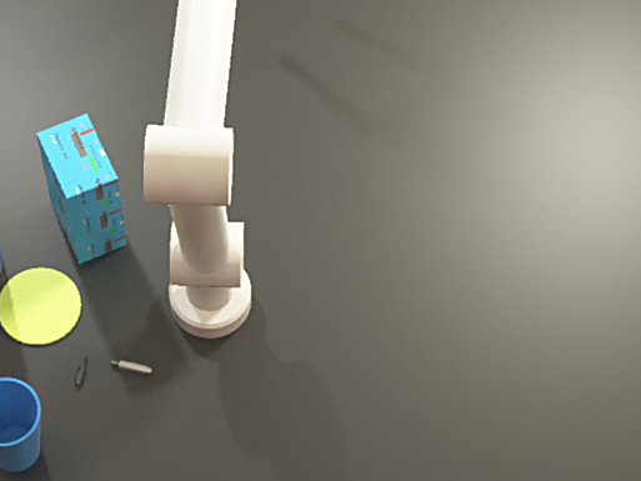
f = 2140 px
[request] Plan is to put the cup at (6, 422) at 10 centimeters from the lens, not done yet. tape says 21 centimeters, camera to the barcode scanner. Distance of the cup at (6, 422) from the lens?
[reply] 239 centimeters.
